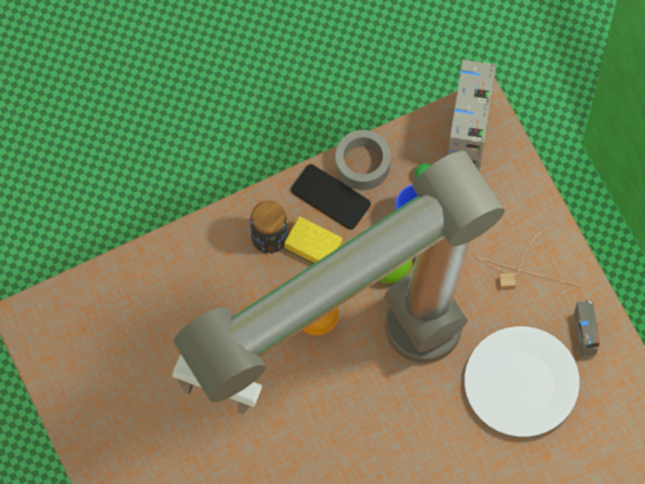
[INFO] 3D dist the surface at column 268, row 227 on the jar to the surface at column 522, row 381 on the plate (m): 0.6
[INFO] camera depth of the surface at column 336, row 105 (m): 6.3
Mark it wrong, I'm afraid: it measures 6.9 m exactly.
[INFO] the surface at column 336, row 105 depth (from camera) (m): 6.9
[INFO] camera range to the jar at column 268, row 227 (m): 5.8
